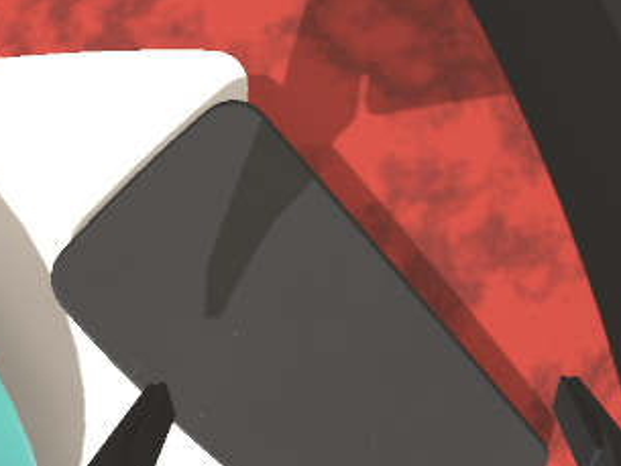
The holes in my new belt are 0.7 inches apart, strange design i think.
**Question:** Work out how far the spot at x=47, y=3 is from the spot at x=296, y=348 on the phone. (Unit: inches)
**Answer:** approximately 5 inches

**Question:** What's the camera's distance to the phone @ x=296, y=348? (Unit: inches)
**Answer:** approximately 5.1 inches

